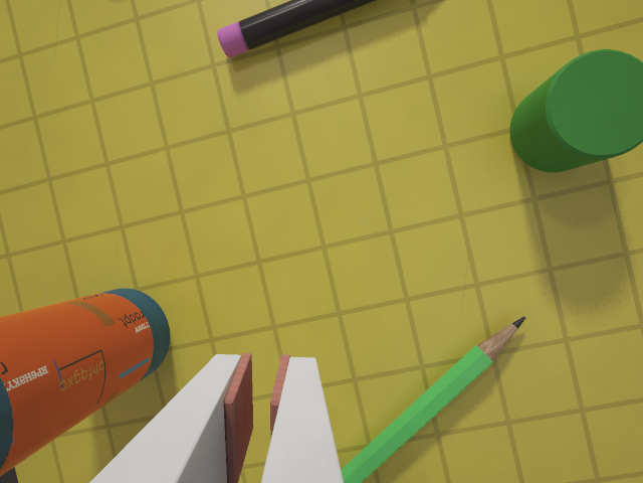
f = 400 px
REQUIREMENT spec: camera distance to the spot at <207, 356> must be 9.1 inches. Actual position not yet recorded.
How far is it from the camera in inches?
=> 7.3 inches.
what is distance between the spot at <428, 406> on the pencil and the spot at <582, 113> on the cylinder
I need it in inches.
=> 4.8 inches.
